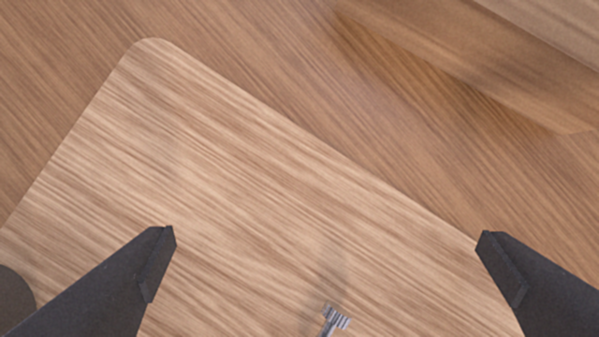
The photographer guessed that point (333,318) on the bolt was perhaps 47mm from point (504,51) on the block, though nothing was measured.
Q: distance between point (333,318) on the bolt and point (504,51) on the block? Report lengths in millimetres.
92

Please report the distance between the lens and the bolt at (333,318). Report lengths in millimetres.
99

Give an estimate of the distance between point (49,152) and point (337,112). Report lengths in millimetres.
96

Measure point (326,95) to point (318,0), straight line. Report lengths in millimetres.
33

